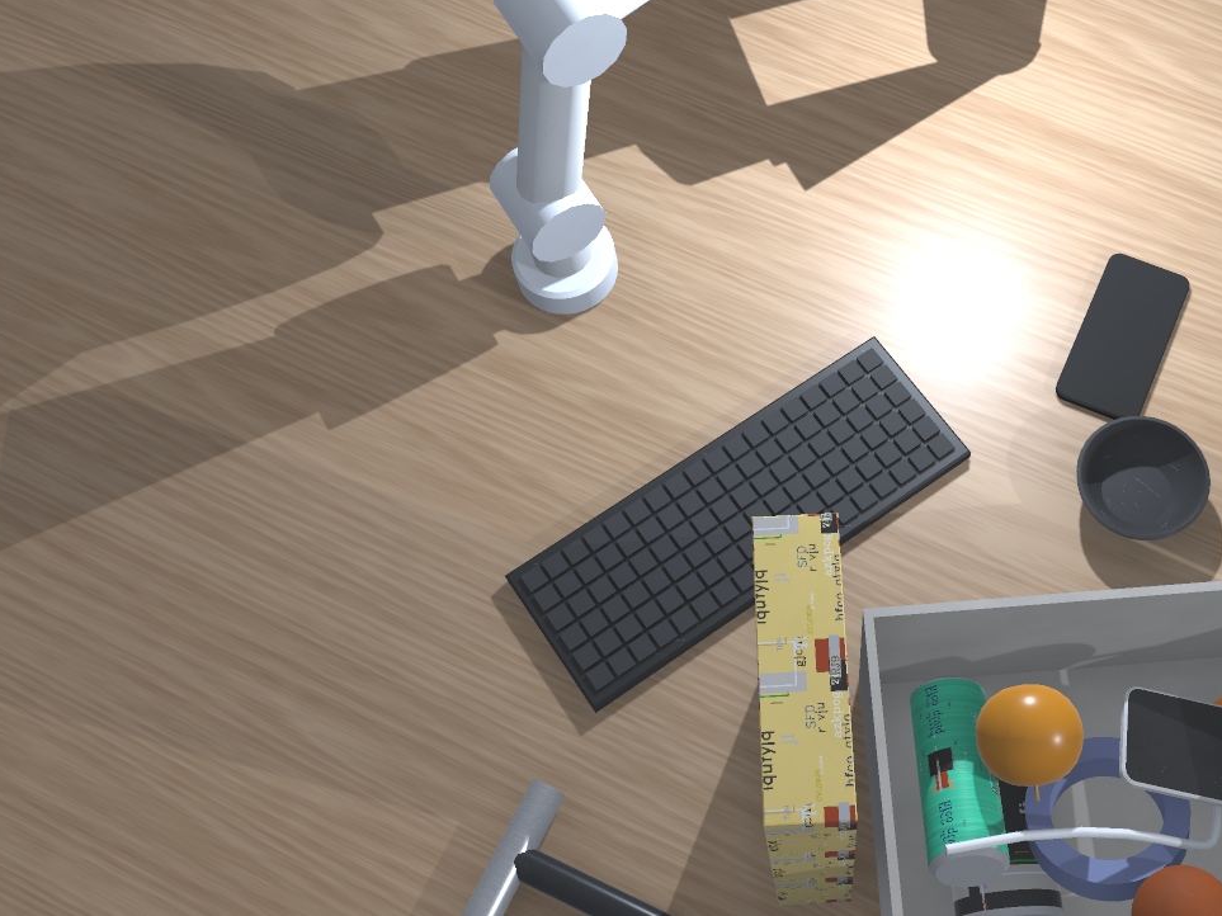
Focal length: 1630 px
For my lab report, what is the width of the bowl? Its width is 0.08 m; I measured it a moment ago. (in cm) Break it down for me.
Real size = 8.0 cm (your figure)
There's nothing to calculate: the width is 8.0 cm.
